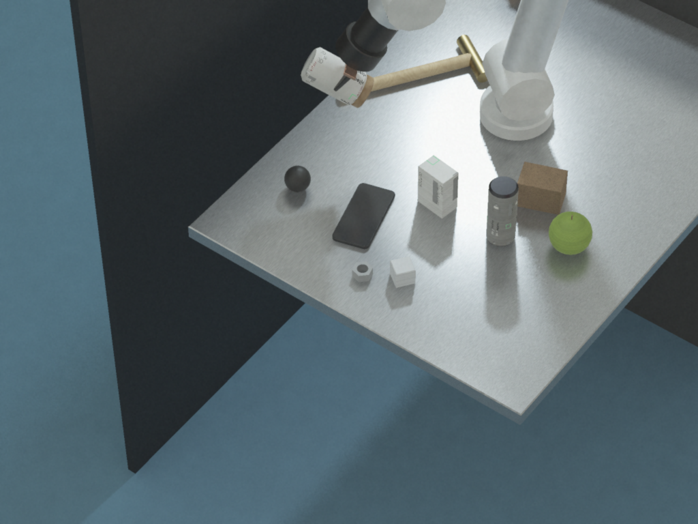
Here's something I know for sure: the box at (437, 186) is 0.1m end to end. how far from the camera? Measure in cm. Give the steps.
Real size ≈ 10.0 cm (from the question)
Edge pixels: (437, 215), (438, 158)
Size in pixels = √((438 - 437)² + (215 - 158)²) = 57 px
Focal length ≈ 2450 px
Depth = focal length · real size / size in pixels = 2450 · 10.0 / 57 = 429.8 cm
